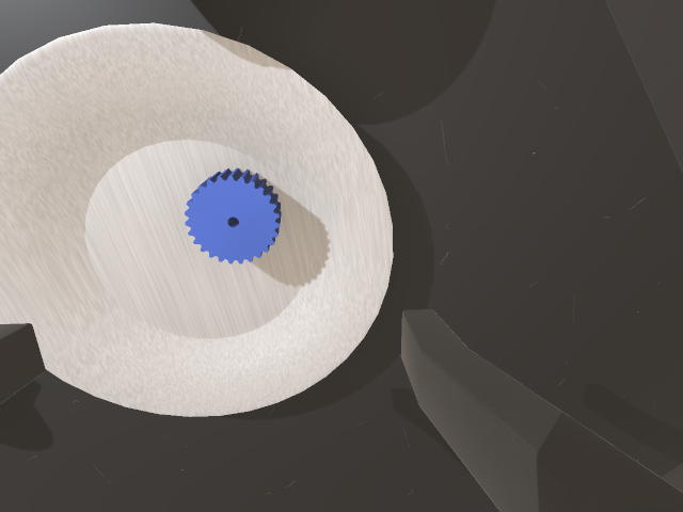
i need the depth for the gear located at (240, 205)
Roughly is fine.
The distance between the lens and the gear located at (240, 205) is 16 cm.
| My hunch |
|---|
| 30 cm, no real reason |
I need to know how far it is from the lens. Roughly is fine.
In camera coordinates, the gear located at (240, 205) has a depth of 16 cm.
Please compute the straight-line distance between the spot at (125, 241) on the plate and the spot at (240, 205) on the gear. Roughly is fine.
The spot at (125, 241) on the plate and the spot at (240, 205) on the gear are 8 cm apart.
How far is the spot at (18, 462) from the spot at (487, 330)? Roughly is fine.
In the real scene, the spot at (18, 462) and the spot at (487, 330) are separated by 35 cm, point to point.
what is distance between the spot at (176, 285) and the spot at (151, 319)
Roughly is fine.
The direct distance between the spot at (176, 285) and the spot at (151, 319) works out to 3 cm.
